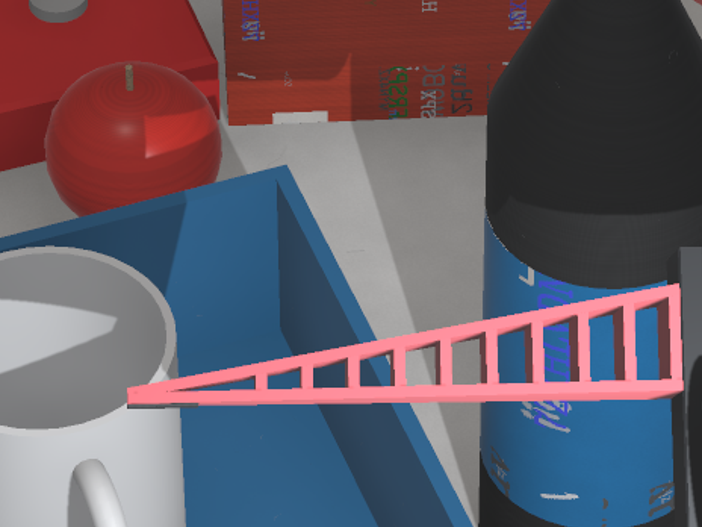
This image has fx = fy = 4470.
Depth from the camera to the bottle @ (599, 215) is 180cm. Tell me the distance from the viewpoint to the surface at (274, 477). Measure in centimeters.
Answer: 202.5cm from the camera.
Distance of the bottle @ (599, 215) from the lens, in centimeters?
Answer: It's 180cm, as stated.
